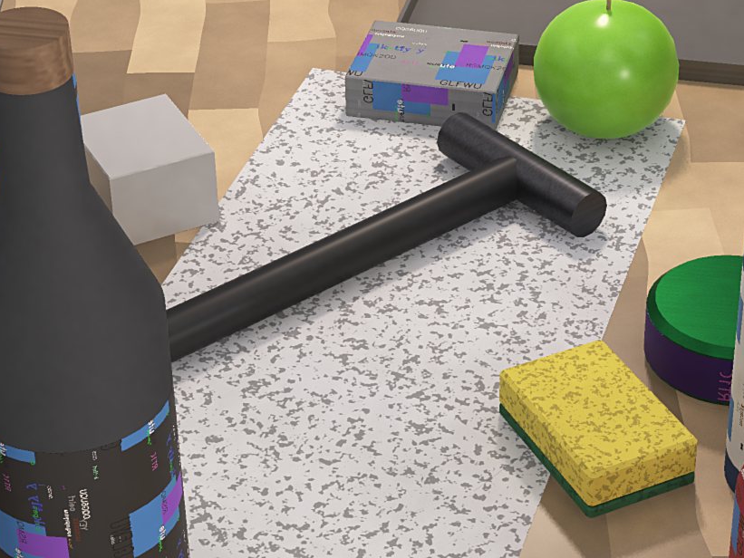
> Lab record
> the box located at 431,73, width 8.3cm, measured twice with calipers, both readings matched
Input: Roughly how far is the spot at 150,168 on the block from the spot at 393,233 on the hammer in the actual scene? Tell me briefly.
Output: Straight line: 11.4cm.
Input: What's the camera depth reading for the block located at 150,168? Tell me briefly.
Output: Depth: 94.9cm.
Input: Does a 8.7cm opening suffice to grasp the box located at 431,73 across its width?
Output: yep
